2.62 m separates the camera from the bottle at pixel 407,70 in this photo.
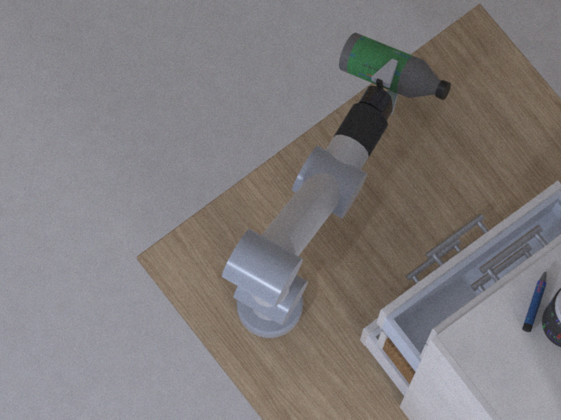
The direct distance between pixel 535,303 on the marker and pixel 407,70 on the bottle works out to 0.48 m.
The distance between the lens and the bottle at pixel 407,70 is 2.62 m.
